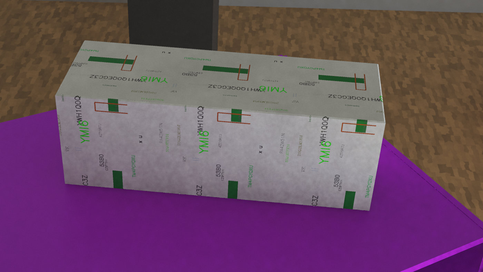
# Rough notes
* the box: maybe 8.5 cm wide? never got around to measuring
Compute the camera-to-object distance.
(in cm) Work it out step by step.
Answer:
True span ~ 10.2 cm
Endpoints: (213, 197), (225, 51)
Span in pixels = sqrt((225 - 213)**2 + (197 - 51)**2) = 146 px
Focal length ~ 770 px
Distance from the camera = focal length * true span / span in pixels = 770 * 10.2 / 146 = 53.8 cm
